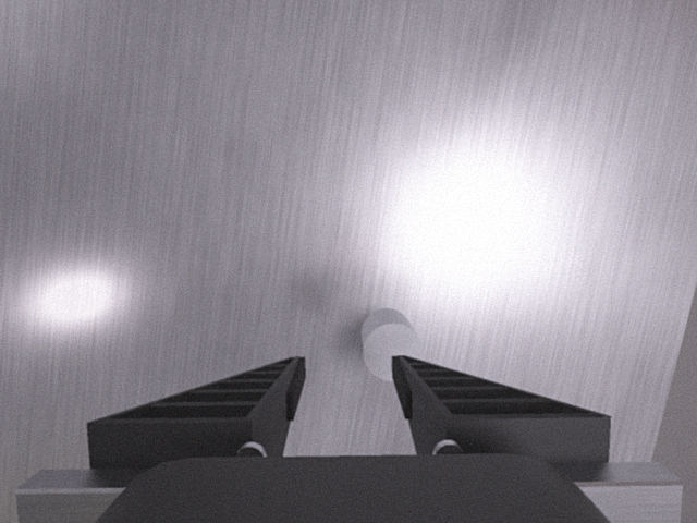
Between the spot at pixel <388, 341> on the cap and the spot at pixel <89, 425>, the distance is 11 cm.
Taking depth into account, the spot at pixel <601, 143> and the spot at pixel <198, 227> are 21 cm apart.
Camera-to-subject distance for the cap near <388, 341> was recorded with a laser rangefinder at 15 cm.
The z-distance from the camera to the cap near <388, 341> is 15 cm.
